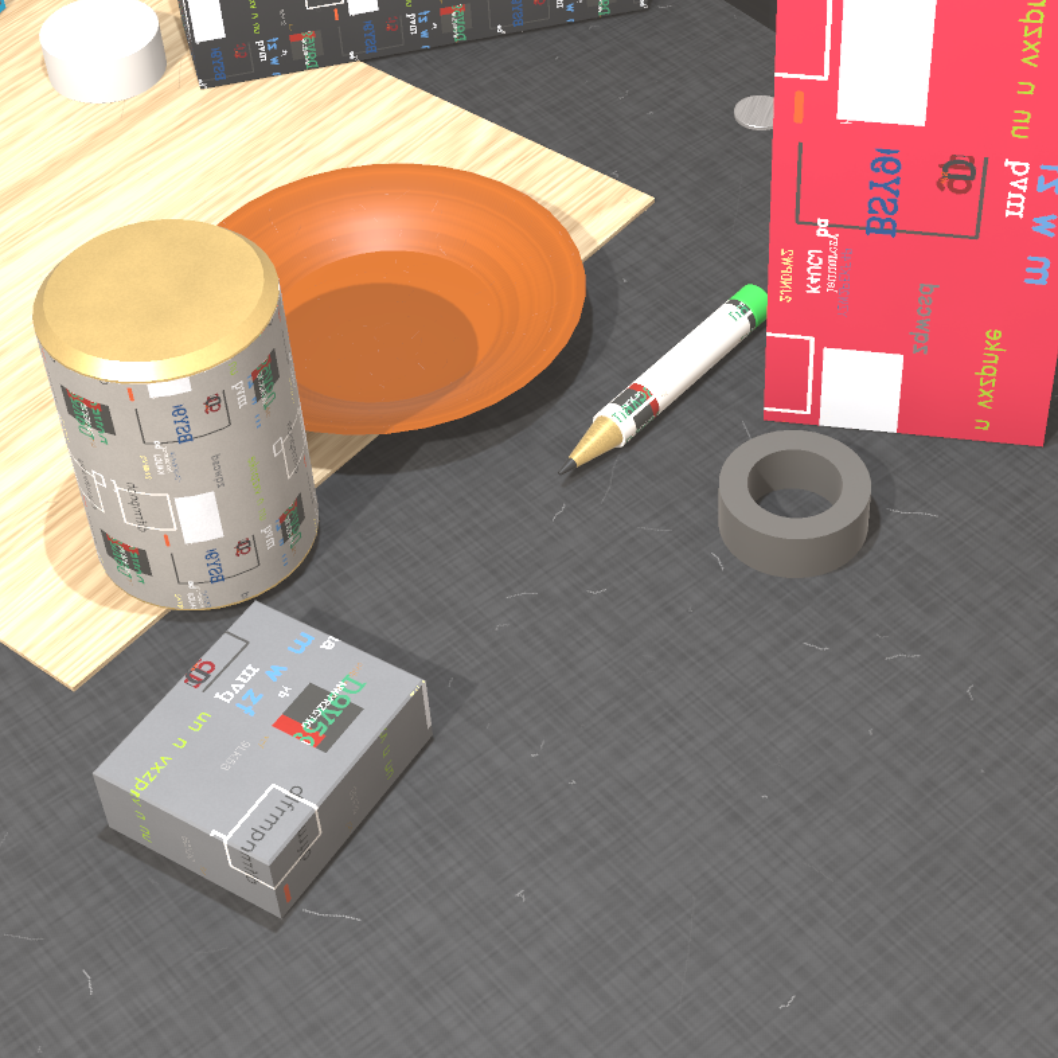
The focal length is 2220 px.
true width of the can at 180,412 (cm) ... 7
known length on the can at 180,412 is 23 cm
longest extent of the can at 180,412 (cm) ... 23
